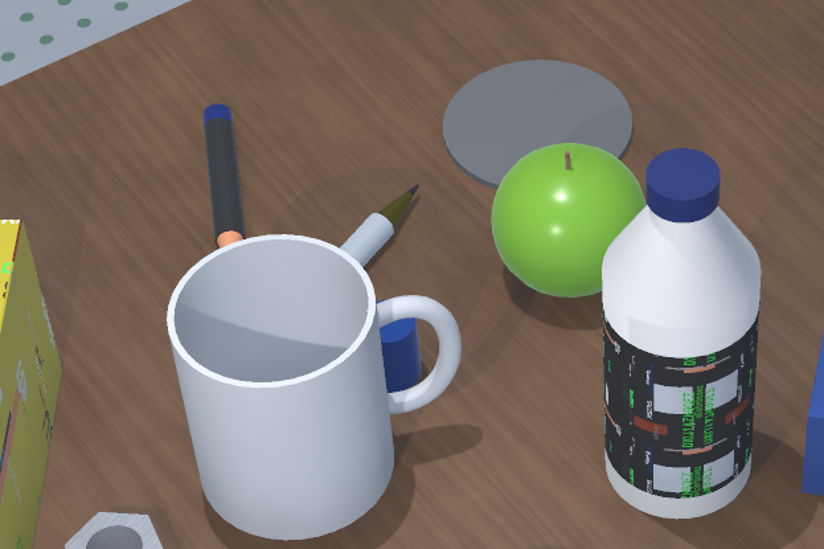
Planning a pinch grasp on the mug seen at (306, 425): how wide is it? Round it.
approx. 12 cm
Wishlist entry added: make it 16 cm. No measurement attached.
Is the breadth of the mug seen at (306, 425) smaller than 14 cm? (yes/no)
yes
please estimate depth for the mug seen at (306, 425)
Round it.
approx. 104 cm
